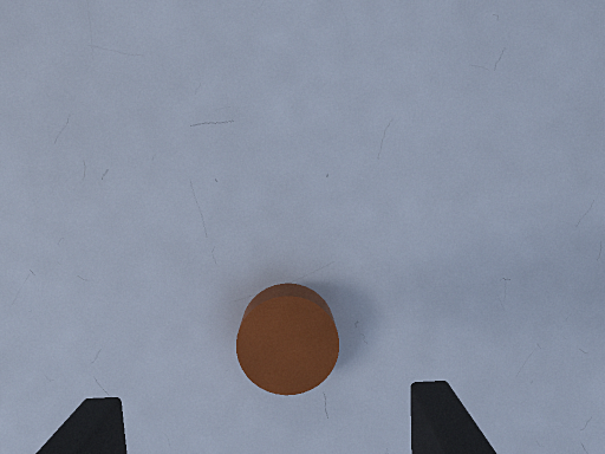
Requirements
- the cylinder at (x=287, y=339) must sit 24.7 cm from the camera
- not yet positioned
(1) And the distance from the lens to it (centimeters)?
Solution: The camera sees the cylinder at (x=287, y=339) at a depth of 20.8 cm.
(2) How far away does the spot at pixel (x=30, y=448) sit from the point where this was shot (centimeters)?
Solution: The range from the camera to the spot at pixel (x=30, y=448) is 23.5 cm.
